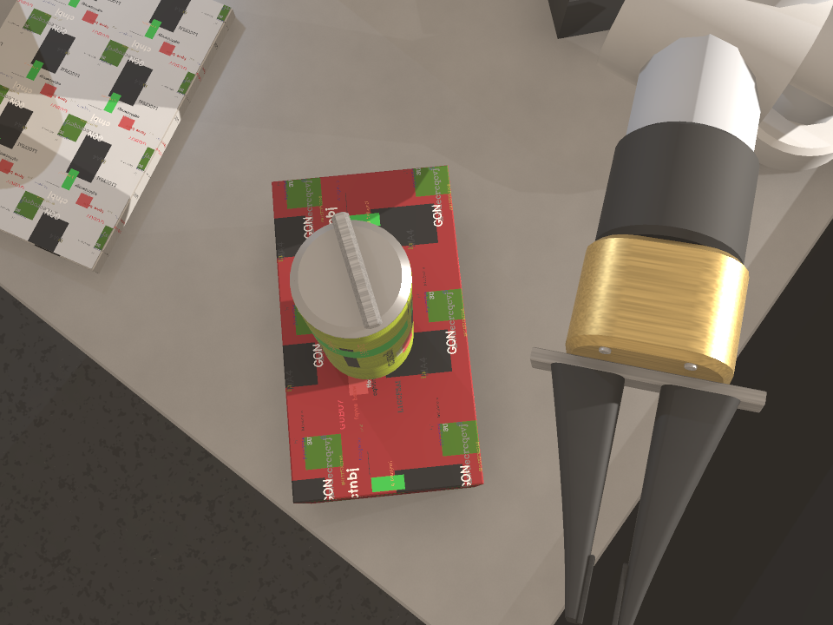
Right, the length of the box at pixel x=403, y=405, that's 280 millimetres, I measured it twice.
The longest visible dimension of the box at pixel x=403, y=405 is 280 millimetres.
